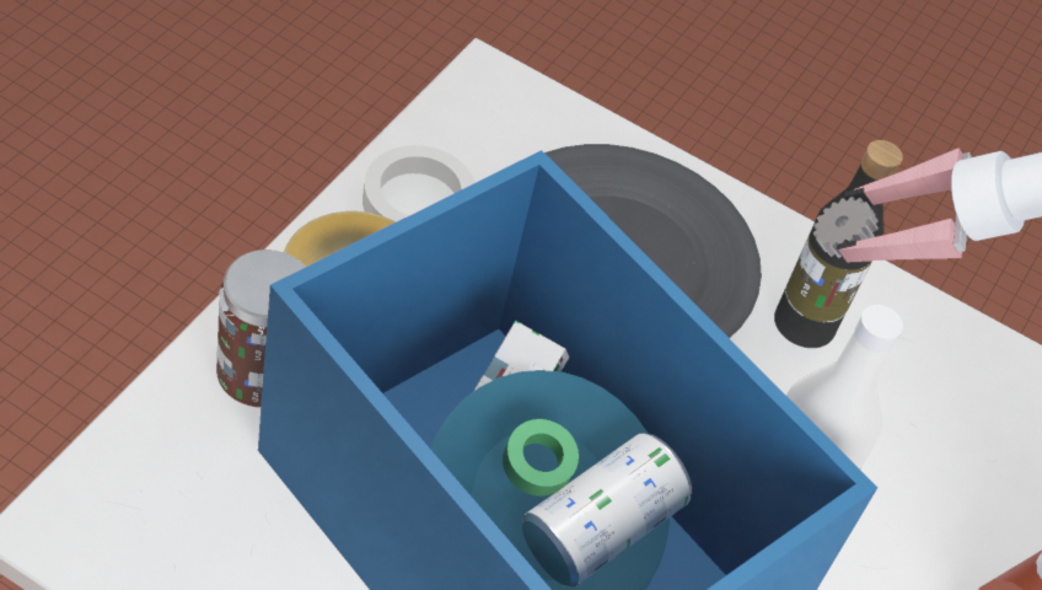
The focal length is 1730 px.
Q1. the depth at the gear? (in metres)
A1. ~1.4 metres.

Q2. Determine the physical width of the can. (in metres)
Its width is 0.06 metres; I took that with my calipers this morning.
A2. 0.06 metres.

